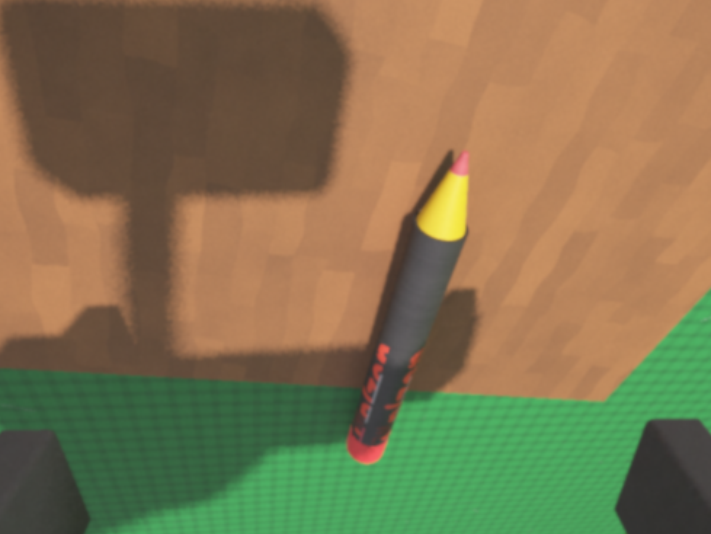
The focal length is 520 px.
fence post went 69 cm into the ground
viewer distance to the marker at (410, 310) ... 16 cm
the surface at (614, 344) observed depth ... 21 cm
